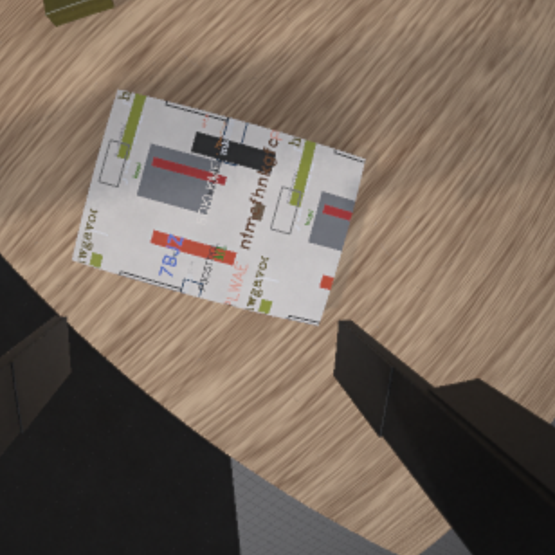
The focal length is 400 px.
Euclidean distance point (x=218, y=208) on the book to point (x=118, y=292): 125 mm
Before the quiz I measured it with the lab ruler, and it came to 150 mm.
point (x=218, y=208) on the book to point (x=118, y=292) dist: 150 mm
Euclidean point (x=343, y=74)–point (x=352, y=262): 212 mm
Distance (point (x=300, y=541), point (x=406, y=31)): 2235 mm
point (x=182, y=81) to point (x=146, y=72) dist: 41 mm
